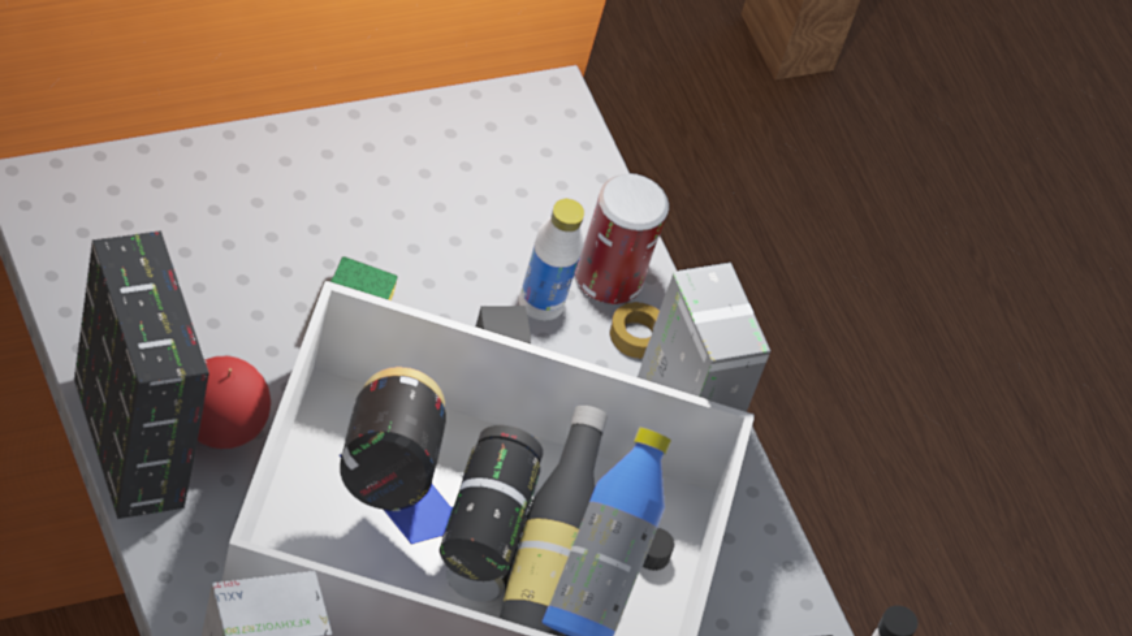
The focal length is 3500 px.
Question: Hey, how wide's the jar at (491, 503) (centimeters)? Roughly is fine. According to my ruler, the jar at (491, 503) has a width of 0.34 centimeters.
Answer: Roughly 6 centimeters. The 0.34 centimeters figure must have the wrong number or unit.

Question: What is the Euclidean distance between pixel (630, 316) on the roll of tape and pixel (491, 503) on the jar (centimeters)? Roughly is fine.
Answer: 36 centimeters

